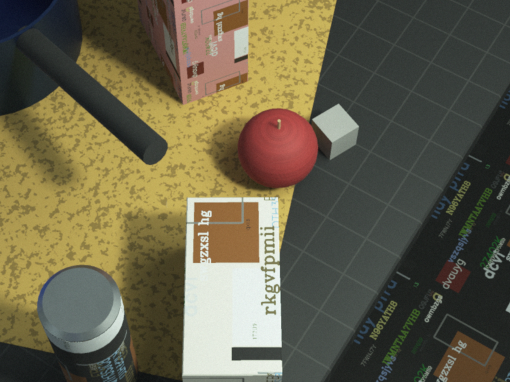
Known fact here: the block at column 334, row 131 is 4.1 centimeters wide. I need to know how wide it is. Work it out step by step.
Actual span: about 4.1 cm (your figure)
So the width is 4.1 cm.
